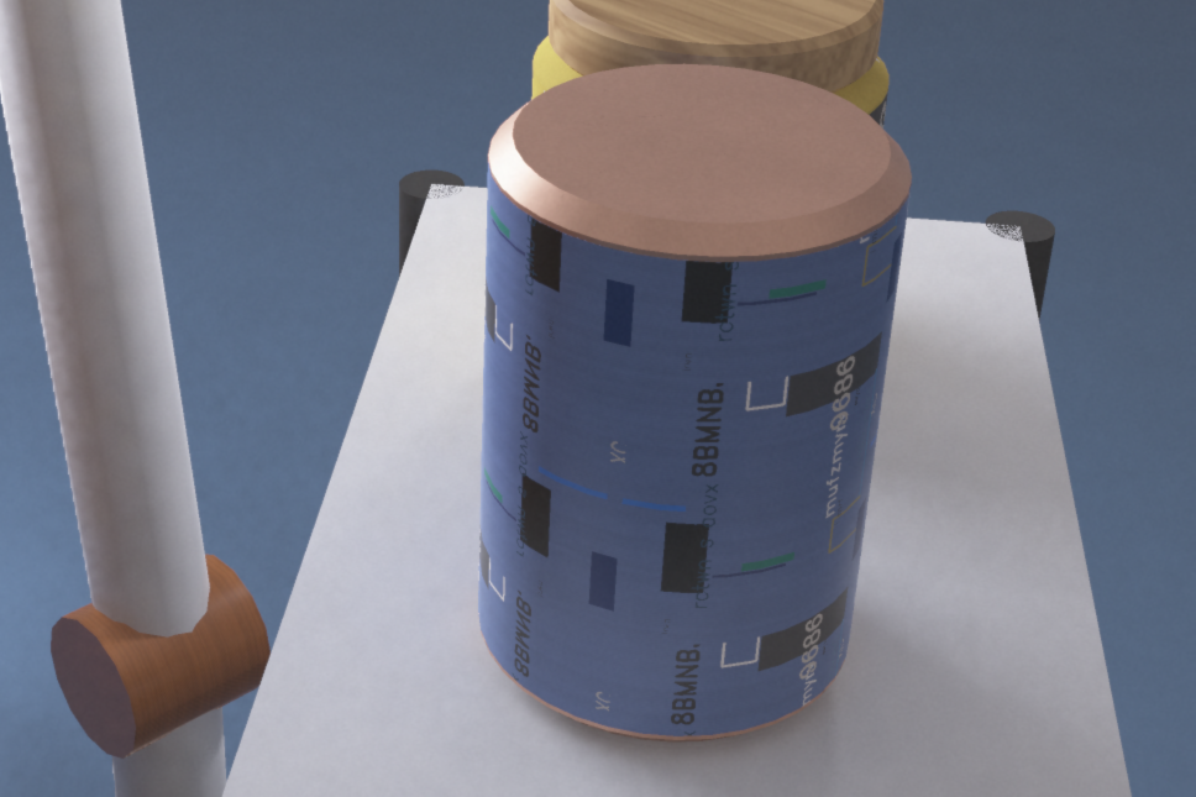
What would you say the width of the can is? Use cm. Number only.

7

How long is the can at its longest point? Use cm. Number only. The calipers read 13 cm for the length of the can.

13

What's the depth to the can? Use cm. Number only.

36

